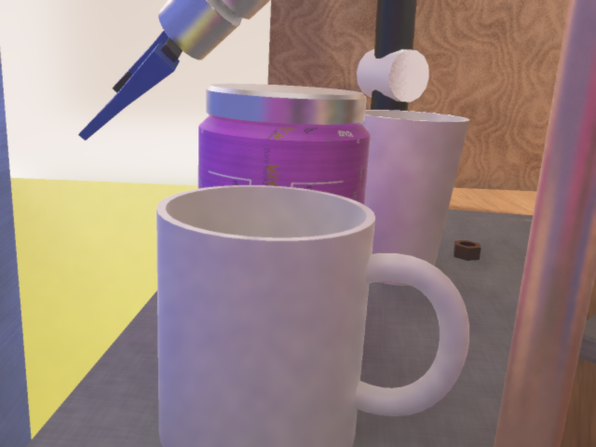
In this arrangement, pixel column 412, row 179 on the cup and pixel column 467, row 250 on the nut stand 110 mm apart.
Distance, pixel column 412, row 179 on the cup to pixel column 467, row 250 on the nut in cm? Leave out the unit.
11
